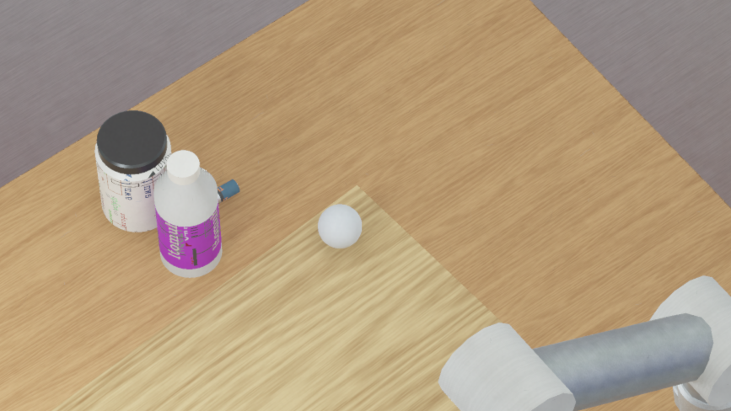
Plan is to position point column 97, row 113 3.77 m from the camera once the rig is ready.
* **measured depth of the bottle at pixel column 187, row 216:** 3.32 m.
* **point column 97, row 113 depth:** 4.52 m.
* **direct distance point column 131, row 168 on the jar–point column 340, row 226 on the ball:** 0.21 m.
